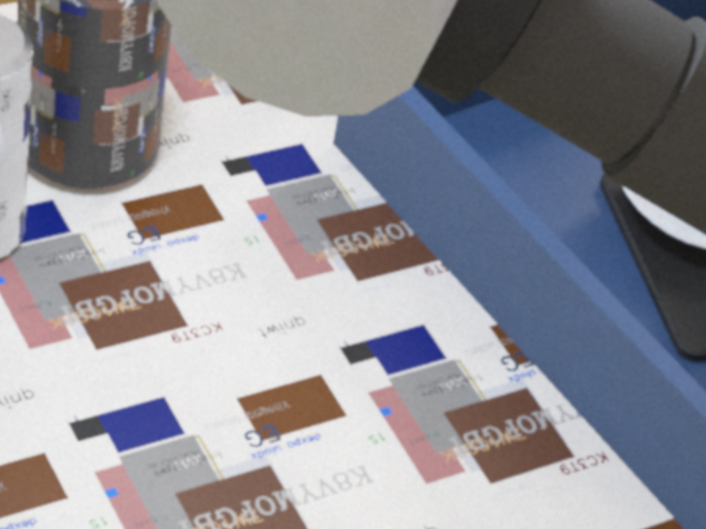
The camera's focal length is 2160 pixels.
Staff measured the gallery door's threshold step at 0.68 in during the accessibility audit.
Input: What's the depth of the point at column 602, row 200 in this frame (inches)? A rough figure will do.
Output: The depth is 50 in.
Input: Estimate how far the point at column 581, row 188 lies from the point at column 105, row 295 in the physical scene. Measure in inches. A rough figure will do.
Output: Somewhere around 12 in.
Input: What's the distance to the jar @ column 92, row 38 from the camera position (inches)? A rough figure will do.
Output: It's roughly 44 in from the lens.
